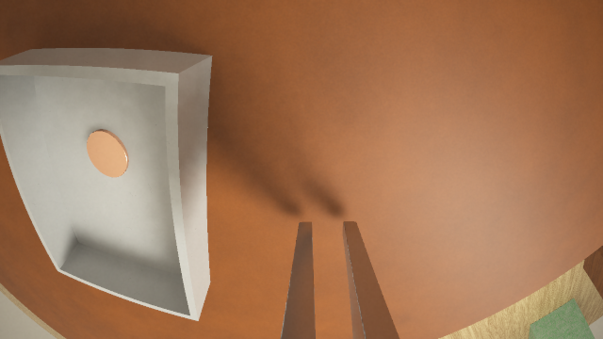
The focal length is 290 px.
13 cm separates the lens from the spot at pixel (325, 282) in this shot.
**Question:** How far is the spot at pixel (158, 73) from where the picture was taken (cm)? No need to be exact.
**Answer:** The camera is 6 cm from the spot at pixel (158, 73).

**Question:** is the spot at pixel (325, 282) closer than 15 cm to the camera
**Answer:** Yes.

